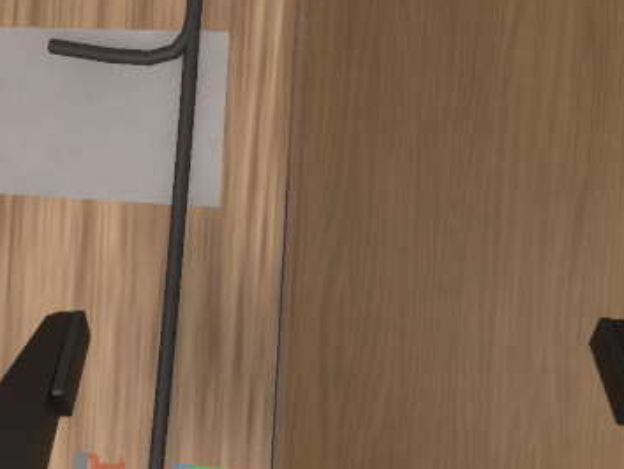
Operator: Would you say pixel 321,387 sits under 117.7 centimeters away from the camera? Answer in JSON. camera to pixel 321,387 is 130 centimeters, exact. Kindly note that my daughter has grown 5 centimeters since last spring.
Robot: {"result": false}
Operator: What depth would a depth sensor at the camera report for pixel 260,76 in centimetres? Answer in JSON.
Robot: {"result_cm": 24.5}
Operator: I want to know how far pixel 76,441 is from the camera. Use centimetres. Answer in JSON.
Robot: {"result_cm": 25.9}
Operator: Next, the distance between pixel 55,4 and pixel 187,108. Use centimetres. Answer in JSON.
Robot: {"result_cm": 5.9}
